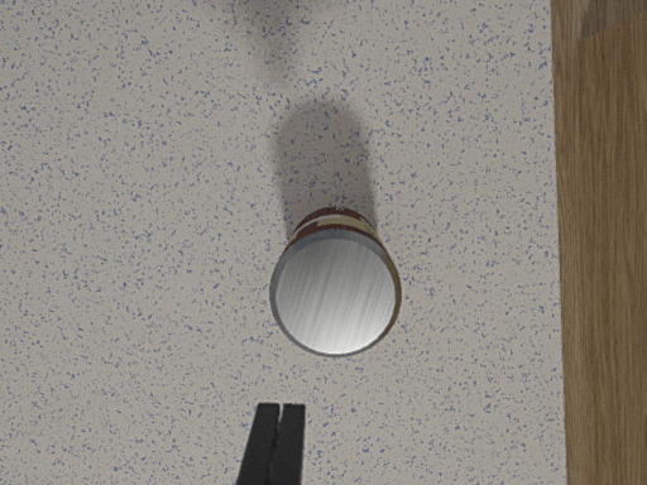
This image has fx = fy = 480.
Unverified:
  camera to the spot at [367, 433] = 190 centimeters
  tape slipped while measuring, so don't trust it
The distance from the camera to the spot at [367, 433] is 38 centimeters.
